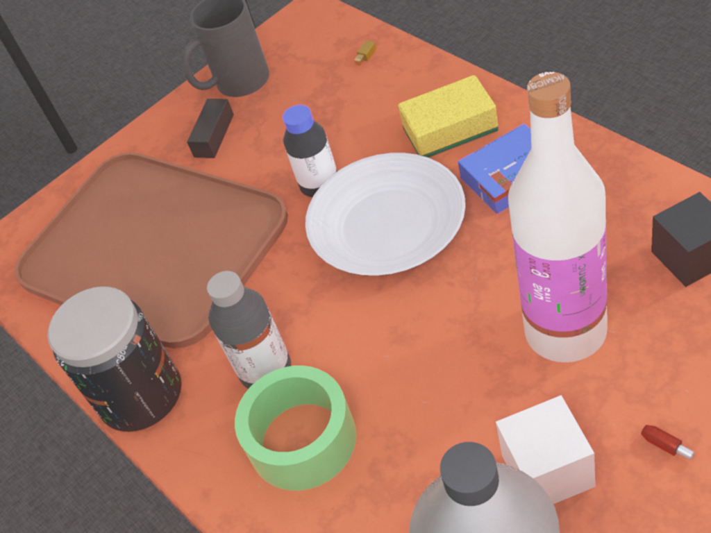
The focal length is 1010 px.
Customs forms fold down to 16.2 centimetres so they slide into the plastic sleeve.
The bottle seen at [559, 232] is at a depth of 78 centimetres.
